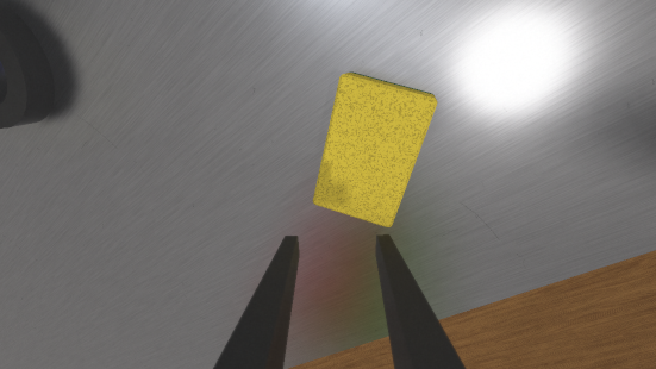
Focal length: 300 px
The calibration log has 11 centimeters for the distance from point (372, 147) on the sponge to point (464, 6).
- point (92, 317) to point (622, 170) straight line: 65 centimeters
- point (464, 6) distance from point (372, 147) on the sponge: 11 centimeters
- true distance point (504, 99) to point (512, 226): 11 centimeters
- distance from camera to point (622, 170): 22 centimeters
